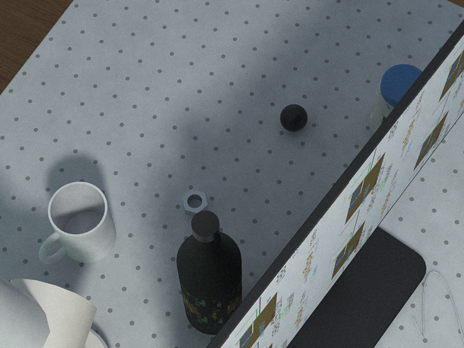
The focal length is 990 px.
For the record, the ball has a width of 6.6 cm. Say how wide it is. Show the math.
Real size = 6.6 cm (as stated)
Answer: 6.6 cm
